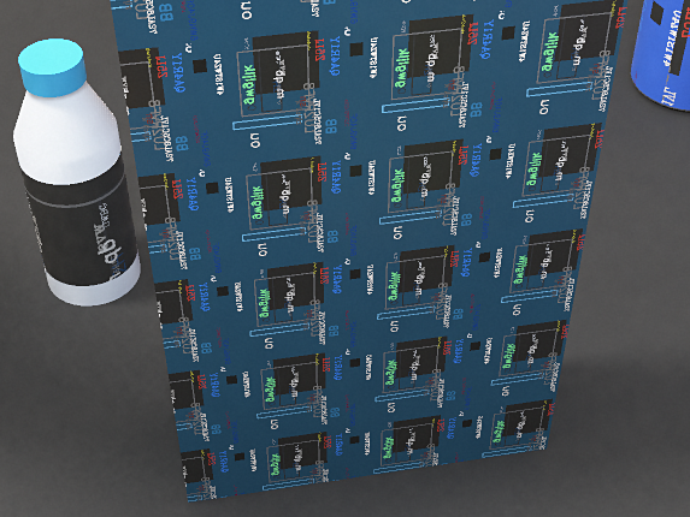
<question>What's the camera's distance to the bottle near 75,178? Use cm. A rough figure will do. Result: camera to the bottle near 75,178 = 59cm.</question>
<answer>59cm</answer>
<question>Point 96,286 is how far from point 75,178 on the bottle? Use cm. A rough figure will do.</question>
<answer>7cm</answer>
